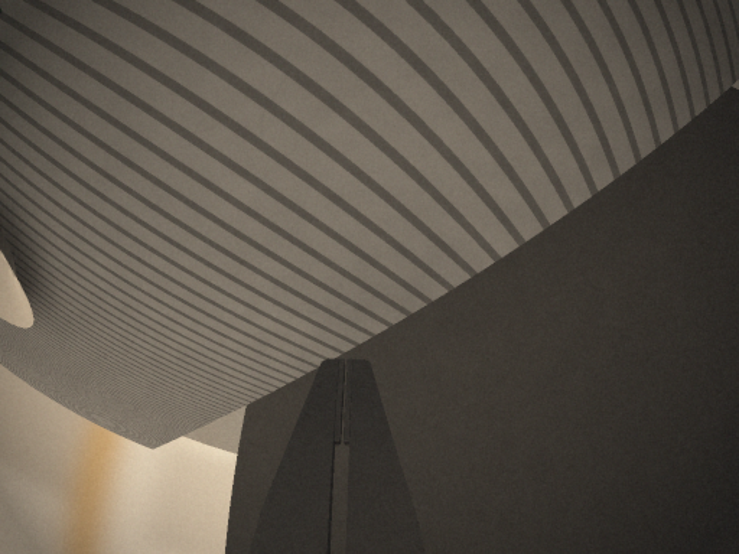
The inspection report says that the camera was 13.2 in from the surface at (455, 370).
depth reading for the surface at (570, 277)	10.9 in
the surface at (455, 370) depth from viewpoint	13.2 in
